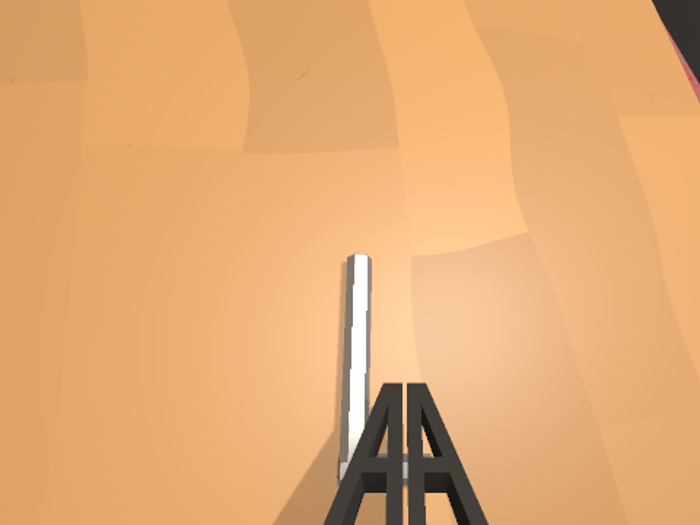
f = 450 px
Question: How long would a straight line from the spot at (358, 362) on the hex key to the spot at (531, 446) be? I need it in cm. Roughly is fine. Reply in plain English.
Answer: The distance from the spot at (358, 362) on the hex key to the spot at (531, 446) is 6 centimeters.

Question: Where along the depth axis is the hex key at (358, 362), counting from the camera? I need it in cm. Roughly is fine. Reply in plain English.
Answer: The camera sees the hex key at (358, 362) at a depth of 13 centimeters.

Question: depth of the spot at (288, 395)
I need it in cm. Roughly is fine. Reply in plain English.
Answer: The spot at (288, 395) sits 13 centimeters from the camera.

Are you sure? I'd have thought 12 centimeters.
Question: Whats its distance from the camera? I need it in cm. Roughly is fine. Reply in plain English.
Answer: The distance between the lens and the spot at (288, 395) is 13 centimeters.

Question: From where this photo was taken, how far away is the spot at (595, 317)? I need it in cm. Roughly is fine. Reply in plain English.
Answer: The range from the camera to the spot at (595, 317) is 15 centimeters.

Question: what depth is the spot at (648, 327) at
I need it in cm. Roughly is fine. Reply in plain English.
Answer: Seen from the camera, the spot at (648, 327) lies at a depth of 15 centimeters.

